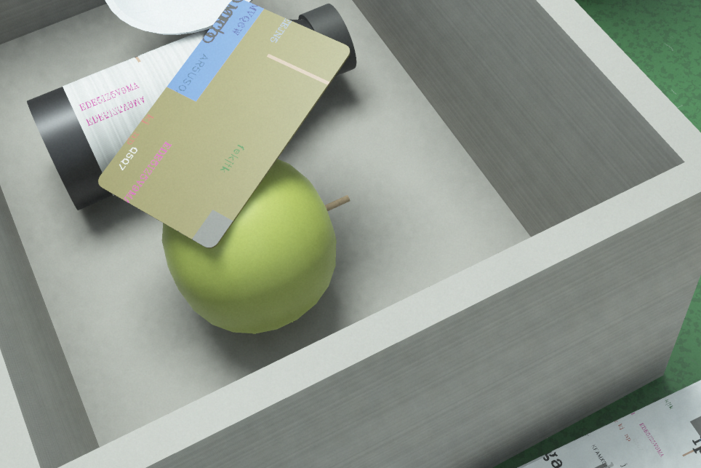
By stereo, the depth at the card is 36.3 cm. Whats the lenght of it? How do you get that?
Depth: about 36.3 cm (your figure)
Opposite edges: (154, 217), (290, 21)
Size in the image = sqrt((290 - 154)^2 + (217 - 21)^2) = 239 px
Focal length: about 1020 px
Physical size = depth * size in the image / focal length = 36.3 * 239 / 1020 = 8.5 cm
